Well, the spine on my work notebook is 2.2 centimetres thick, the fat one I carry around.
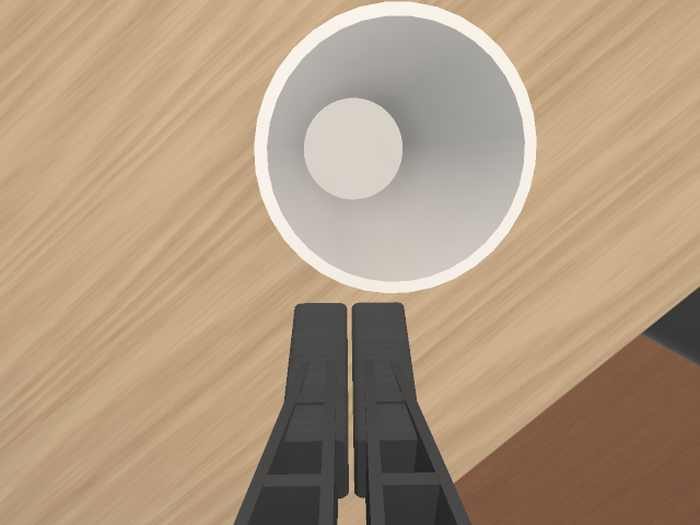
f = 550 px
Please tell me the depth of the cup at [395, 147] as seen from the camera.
23.5 centimetres

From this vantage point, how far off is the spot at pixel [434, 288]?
25.5 centimetres

